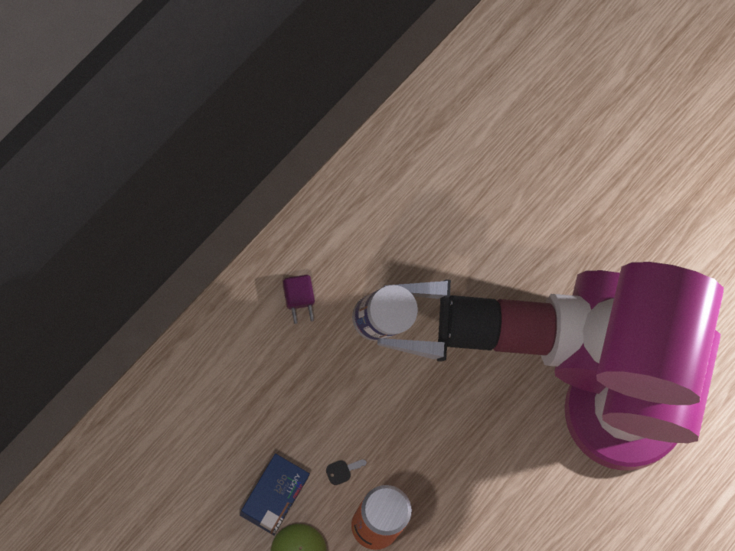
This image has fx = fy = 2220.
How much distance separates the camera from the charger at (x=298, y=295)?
About 2.49 m
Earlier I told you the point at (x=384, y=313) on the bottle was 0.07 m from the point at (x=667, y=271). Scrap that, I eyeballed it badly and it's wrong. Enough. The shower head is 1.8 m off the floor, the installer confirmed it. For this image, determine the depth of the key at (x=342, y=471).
About 2.46 m
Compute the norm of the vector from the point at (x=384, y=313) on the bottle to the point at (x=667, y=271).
About 0.32 m
